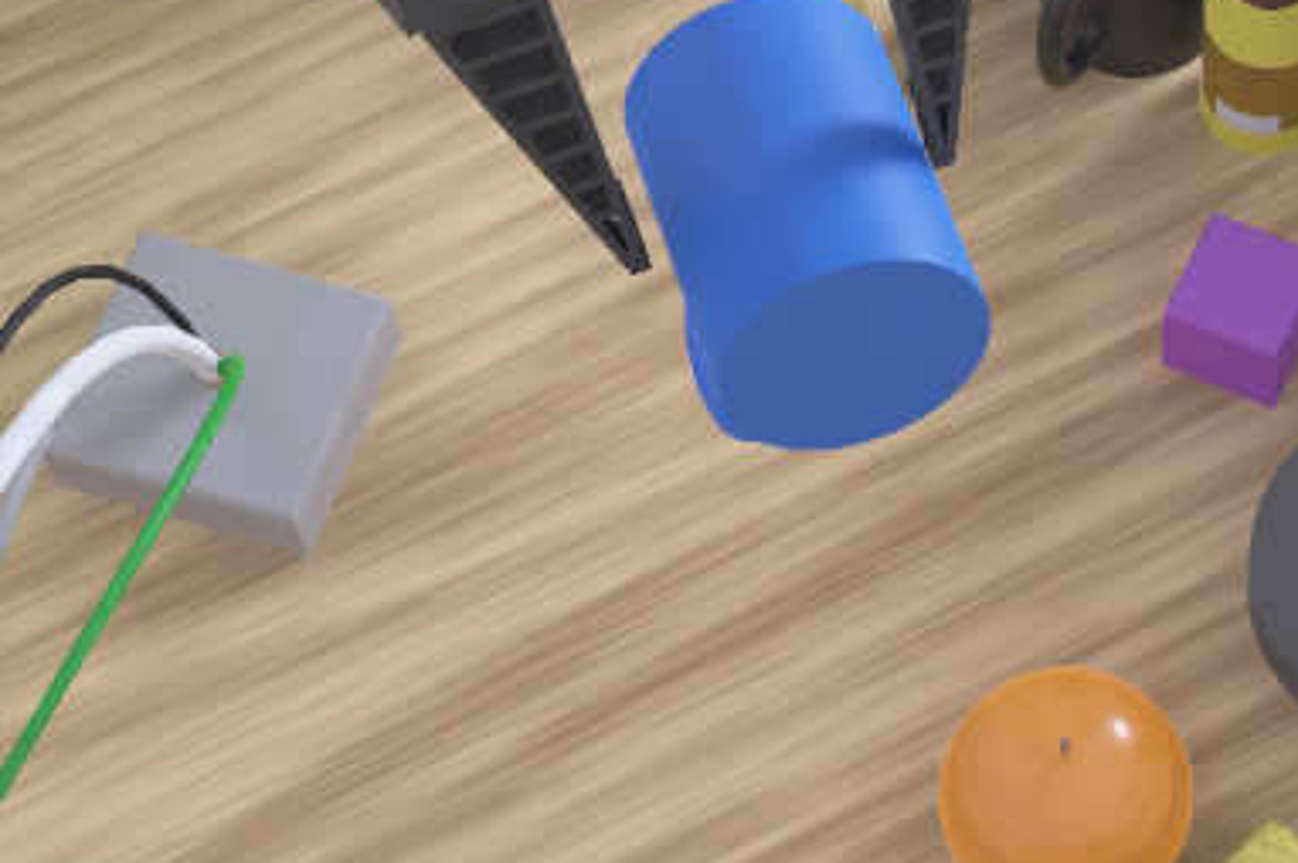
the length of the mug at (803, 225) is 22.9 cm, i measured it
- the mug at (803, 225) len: 22.9 cm
